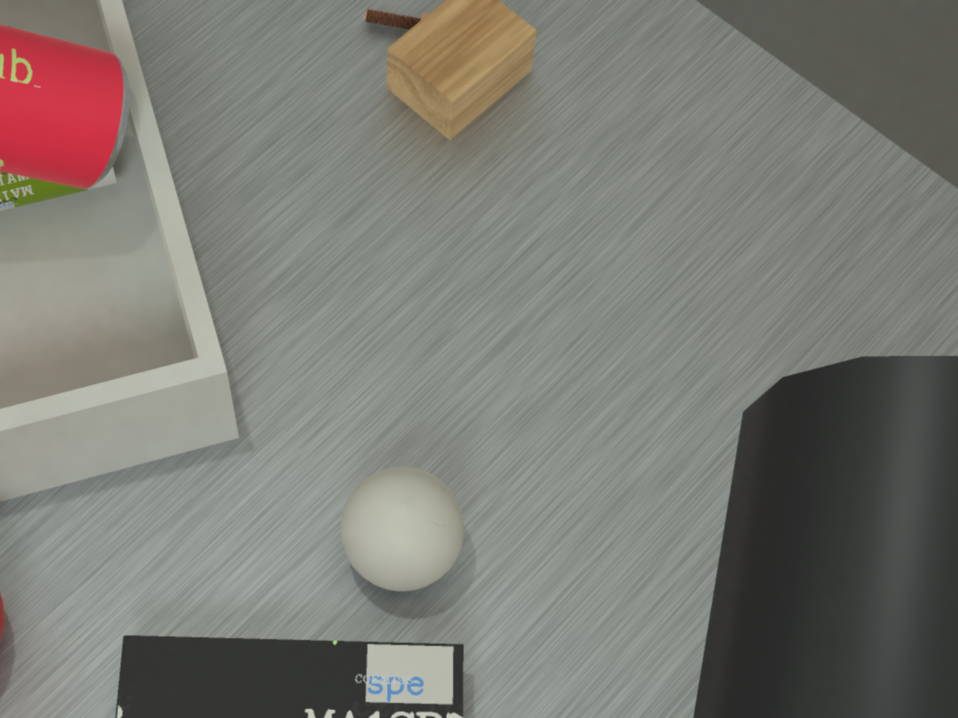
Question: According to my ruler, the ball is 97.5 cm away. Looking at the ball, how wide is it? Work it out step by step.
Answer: Distance ≈ 97.5 cm (given)
Edge pixels: (358, 572), (445, 485)
Apparent size = sqrt((445 - 358)^2 + (572 - 485)^2) = 123 px
Focal length ≈ 1690 px
Actual size = distance * apparent size / focal length = 97.5 * 123 / 1690 = 7.1 cm
